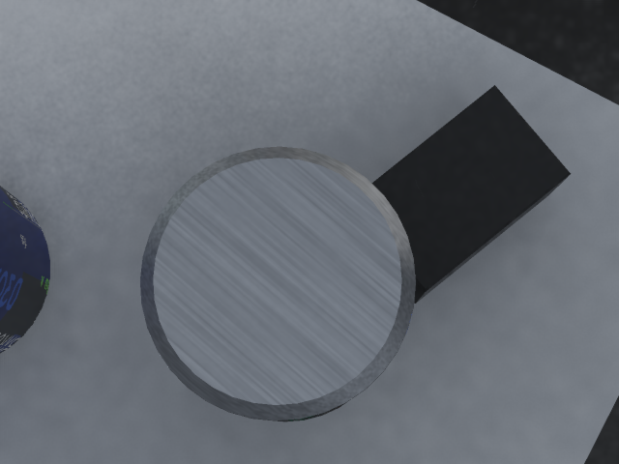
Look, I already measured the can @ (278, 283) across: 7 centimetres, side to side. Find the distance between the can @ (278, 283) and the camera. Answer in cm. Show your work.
Actual span ≈ 7.0 cm (given)
Endpoints: (180, 380), (375, 186)
Apparent span = sqrt((375 - 180)^2 + (380 - 186)^2) = 275 px
Focal length ≈ 1260 px
Depth = focal length * actual span / apparent span = 1260 * 7.0 / 275 = 32.1 cm
